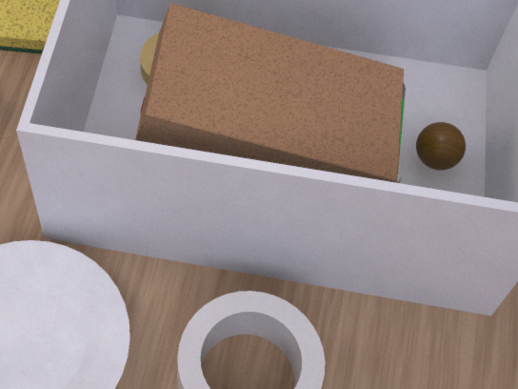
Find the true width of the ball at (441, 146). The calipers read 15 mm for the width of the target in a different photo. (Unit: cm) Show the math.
Distance from the camera ≈ 81.2 cm
Edge pixels: (416, 146), (465, 146)
Size in the image = 465 − 416 = 49 px
Focal length ≈ 930 px
True size = distance from the camera × size in the image / focal length = 81.2 × 49 / 930 = 4.3 cm
